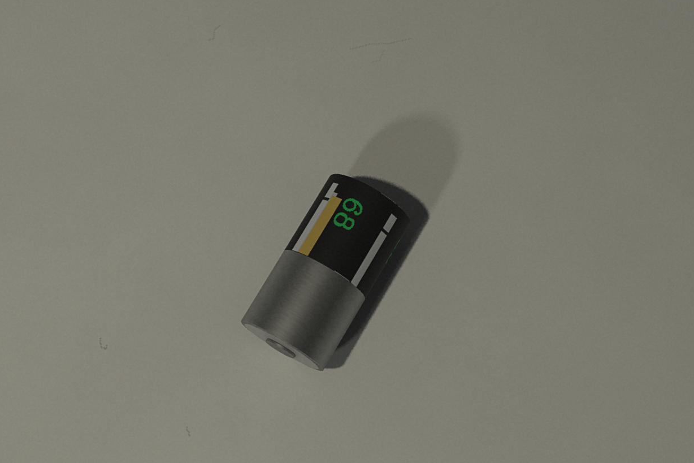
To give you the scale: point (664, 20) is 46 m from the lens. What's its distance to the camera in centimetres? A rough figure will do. 46 m can't be right. It looks like about 46cm.
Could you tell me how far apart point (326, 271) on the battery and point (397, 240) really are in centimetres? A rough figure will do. approximately 3cm
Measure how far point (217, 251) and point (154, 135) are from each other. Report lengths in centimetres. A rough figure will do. approximately 5cm
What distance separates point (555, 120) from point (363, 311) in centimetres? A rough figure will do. approximately 10cm
